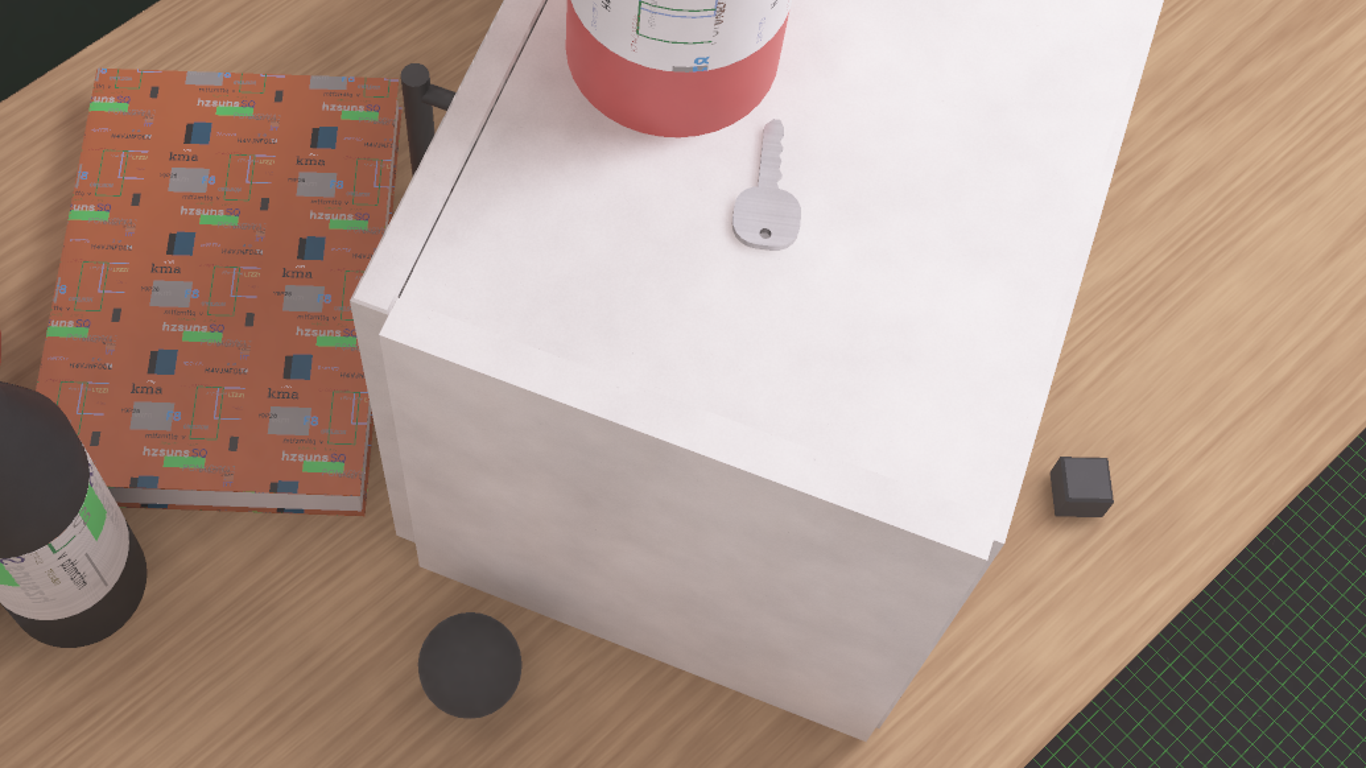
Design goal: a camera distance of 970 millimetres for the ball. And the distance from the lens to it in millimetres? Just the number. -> 722
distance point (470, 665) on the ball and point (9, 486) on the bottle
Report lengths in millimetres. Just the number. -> 199
